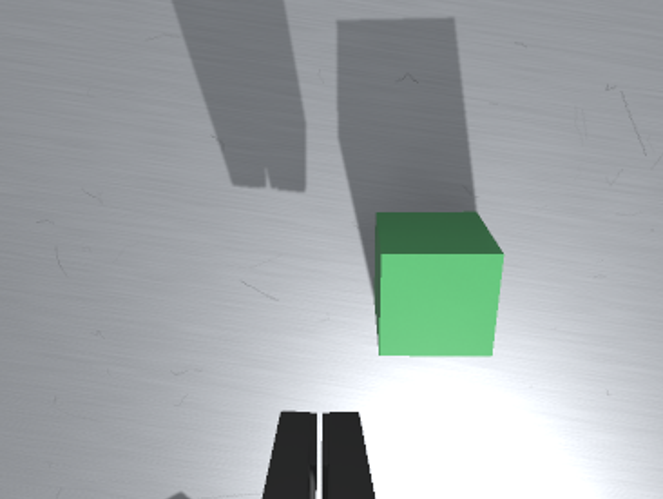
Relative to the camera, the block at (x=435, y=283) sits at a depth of 111mm.
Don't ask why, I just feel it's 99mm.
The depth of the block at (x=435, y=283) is 111mm.
